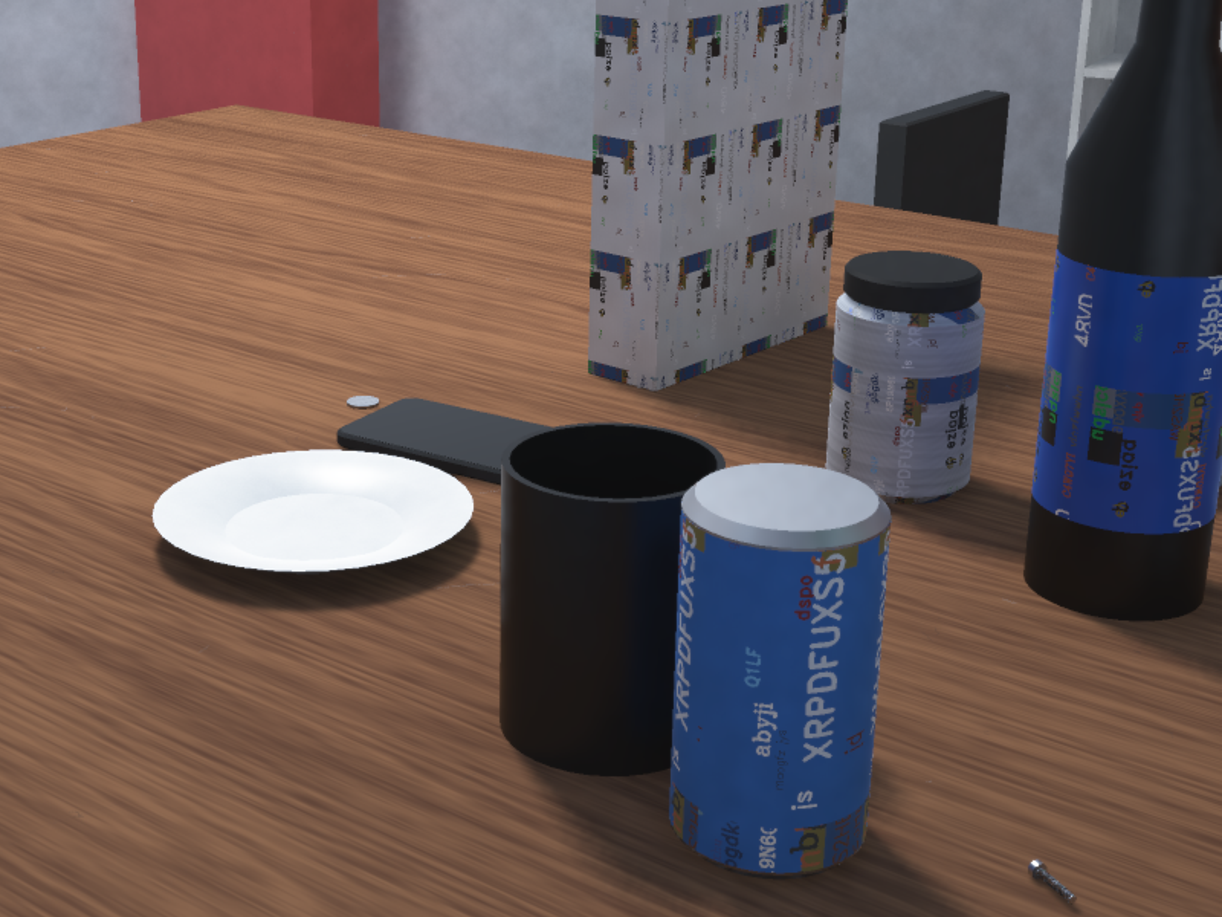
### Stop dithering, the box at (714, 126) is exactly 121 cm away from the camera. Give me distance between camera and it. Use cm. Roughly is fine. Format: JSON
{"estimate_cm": 121}

